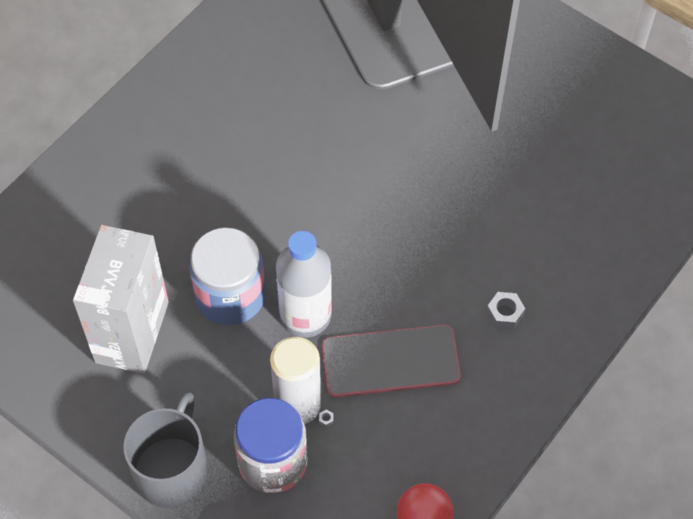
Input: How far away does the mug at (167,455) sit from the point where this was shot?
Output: 1.63 m.
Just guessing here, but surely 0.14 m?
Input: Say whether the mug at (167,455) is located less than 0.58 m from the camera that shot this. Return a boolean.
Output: False
